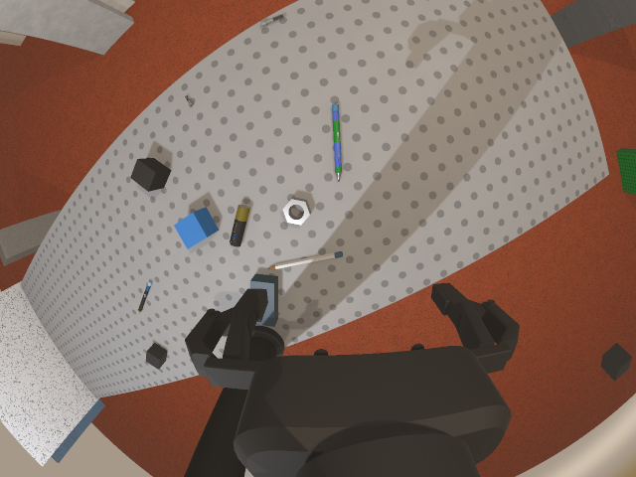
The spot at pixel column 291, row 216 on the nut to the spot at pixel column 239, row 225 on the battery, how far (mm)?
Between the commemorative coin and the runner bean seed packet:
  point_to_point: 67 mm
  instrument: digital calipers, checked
About 88 mm
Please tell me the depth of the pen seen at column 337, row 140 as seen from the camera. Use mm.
About 407 mm
